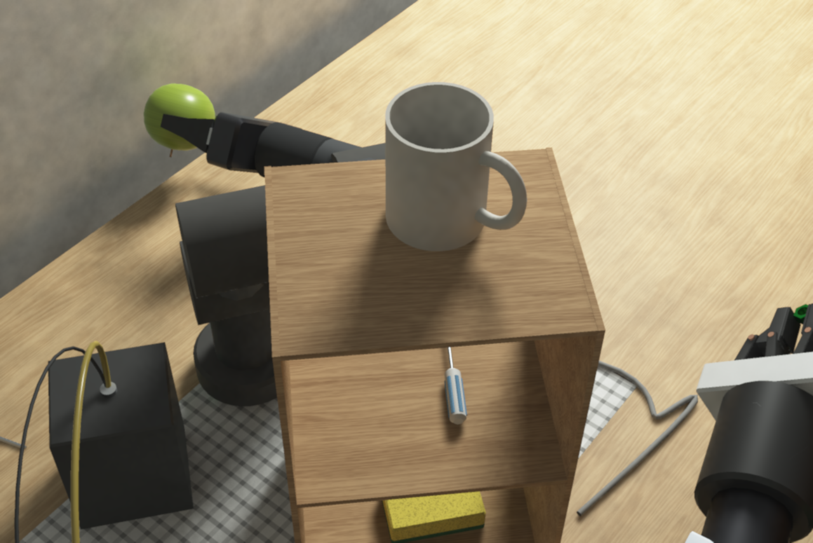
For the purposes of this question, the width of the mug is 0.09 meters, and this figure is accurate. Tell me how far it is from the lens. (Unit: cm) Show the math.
Real size ≈ 9.0 cm (as stated)
Edge pixels: (386, 166), (513, 165)
Apparent size = √((513 − 386)² + (166 − 165)²) = 127 px
Focal length ≈ 1160 px
Distance from the camera = focal length × real size / apparent size = 1160 × 9.0 / 127 = 82.2 cm
